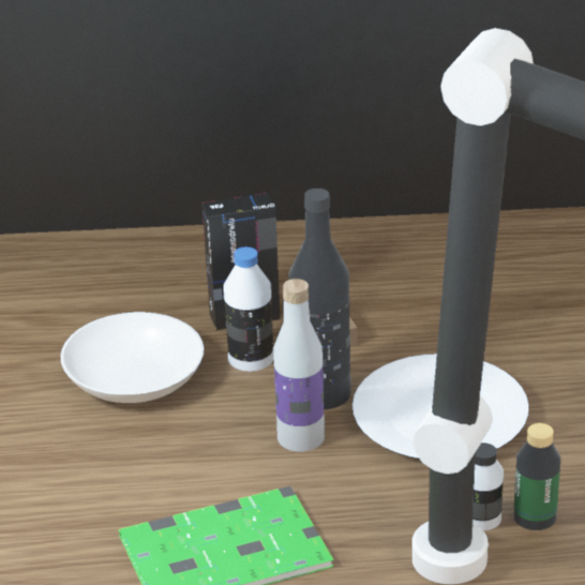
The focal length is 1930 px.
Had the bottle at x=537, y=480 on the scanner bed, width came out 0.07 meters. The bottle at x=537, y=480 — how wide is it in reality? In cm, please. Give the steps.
True span: about 7.0 cm (as stated)
No estimate is needed, so the answer is 7.0 cm.
